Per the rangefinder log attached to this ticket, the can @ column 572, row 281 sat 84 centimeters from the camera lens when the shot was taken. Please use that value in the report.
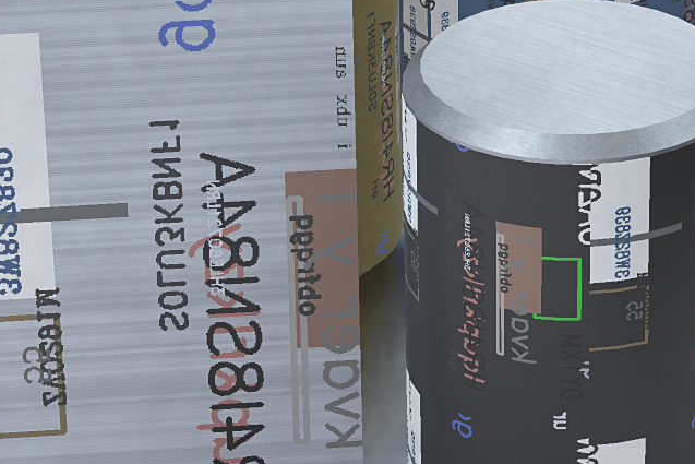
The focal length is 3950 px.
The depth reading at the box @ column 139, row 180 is 86.8 centimeters.
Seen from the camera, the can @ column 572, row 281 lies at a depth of 84 centimeters.
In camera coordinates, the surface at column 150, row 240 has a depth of 87.5 centimeters.
